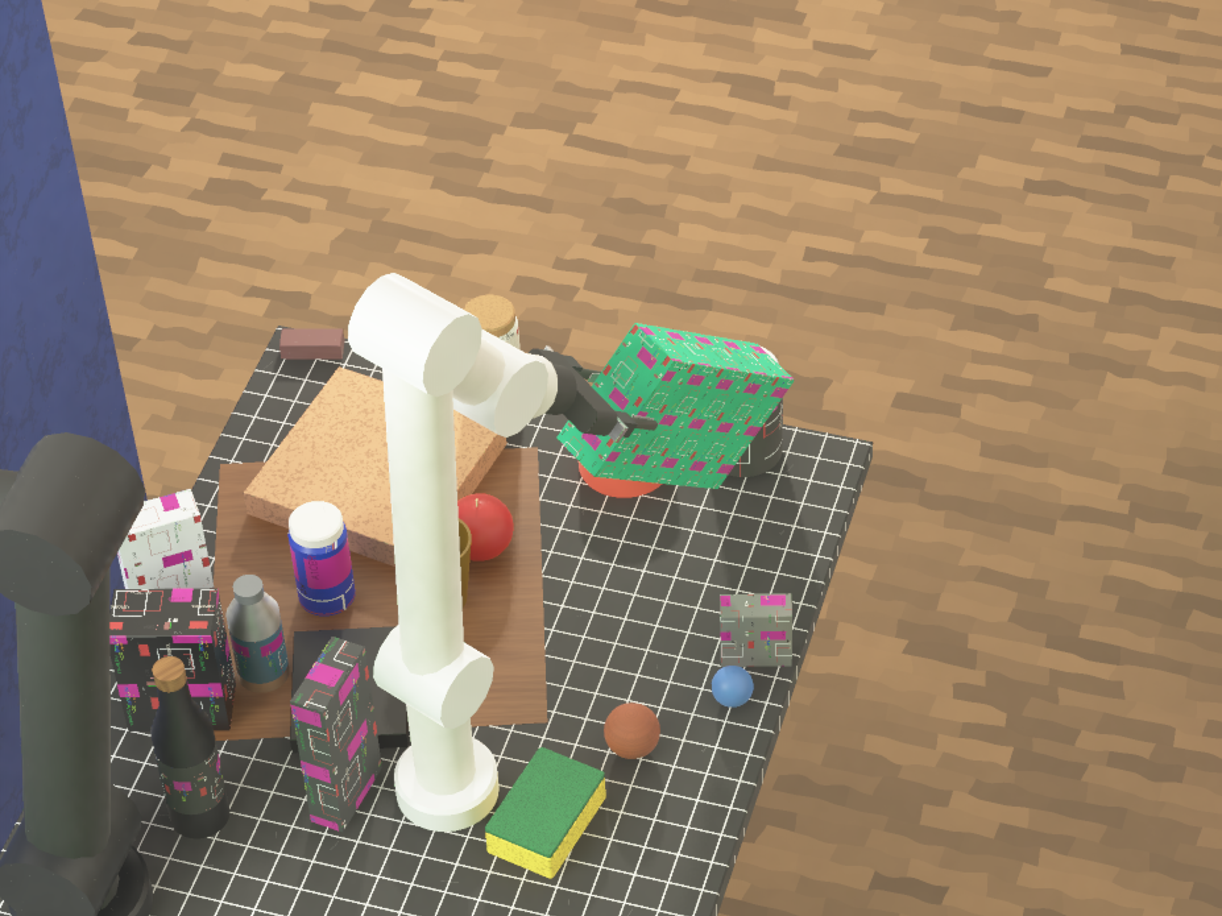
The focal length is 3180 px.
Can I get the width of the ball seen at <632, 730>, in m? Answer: 0.06 metres
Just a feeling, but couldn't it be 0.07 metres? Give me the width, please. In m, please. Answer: 0.06 metres
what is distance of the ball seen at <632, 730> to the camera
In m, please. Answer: 3.18 metres
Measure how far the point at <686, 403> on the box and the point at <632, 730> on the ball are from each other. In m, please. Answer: 0.33 metres
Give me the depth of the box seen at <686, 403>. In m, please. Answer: 3.14 metres
